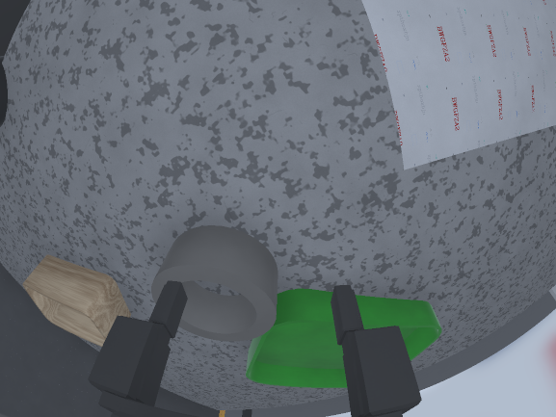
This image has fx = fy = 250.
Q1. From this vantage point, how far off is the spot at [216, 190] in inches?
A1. 7.2 inches

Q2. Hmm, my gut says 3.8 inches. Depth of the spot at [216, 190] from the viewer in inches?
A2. 7.2 inches

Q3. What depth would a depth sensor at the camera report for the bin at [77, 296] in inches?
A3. 8.1 inches

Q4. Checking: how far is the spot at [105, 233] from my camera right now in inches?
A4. 8.3 inches

